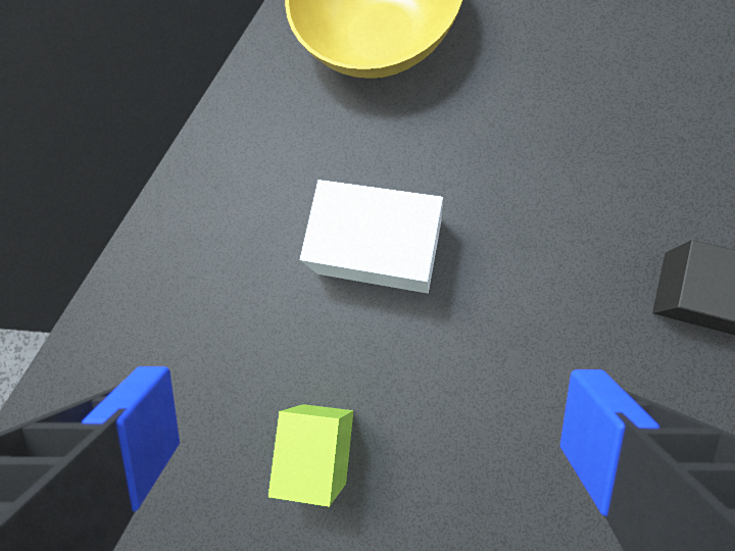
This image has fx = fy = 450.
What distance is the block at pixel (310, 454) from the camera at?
roughly 0.3 metres
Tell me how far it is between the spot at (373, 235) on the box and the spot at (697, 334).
roughly 0.25 metres
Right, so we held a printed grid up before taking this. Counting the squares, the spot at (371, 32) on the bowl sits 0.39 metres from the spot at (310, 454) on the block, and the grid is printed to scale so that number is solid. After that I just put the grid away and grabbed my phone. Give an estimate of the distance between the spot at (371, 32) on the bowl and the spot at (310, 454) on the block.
0.39 metres
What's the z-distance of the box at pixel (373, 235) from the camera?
roughly 0.35 metres
